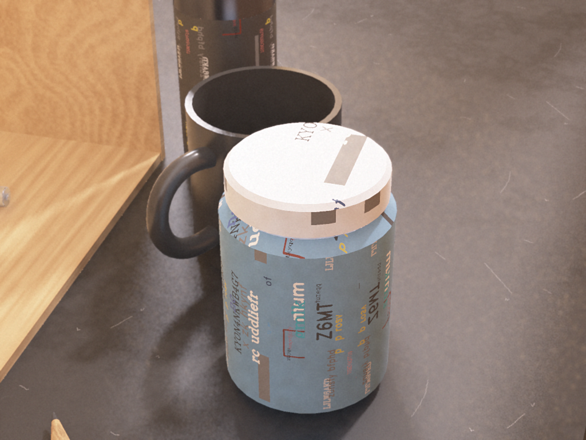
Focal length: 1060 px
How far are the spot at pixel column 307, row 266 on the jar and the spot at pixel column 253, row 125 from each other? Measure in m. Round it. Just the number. 0.17
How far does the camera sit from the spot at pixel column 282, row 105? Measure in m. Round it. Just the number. 0.52
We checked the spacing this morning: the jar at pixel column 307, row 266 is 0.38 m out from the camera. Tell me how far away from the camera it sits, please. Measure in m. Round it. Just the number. 0.38
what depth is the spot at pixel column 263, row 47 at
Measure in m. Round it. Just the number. 0.54
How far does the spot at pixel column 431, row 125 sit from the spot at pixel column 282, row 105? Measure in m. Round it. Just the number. 0.13
